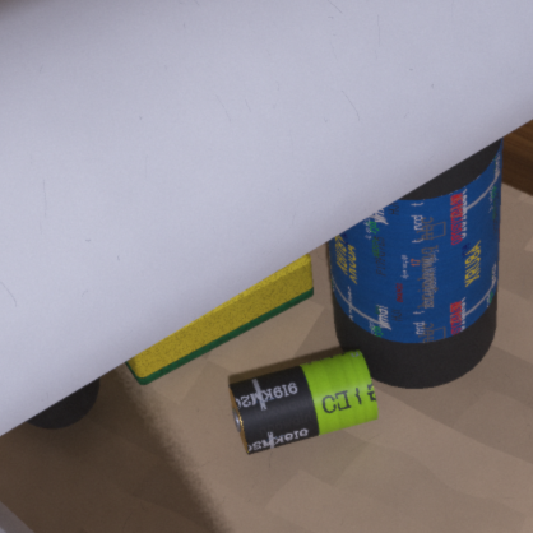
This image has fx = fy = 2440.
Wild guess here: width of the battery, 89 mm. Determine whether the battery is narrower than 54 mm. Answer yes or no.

yes

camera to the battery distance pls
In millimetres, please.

Depth: 1083 mm.

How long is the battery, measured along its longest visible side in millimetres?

I'd put the battery at 63 mm.

